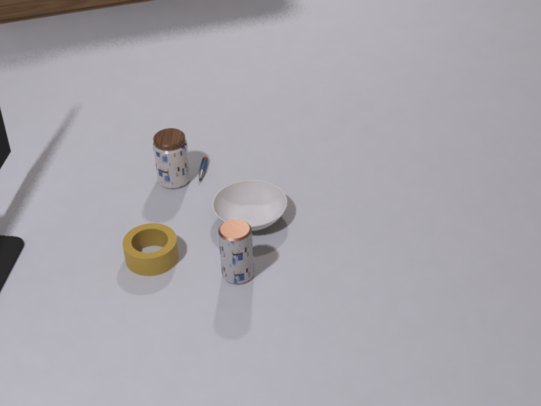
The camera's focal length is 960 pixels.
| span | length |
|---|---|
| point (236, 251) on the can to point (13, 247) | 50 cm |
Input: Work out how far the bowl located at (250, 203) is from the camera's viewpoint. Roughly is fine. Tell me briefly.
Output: The camera is 211 cm from the bowl located at (250, 203).
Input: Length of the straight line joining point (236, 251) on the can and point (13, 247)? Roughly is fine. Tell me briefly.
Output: Straight line: 50 cm.
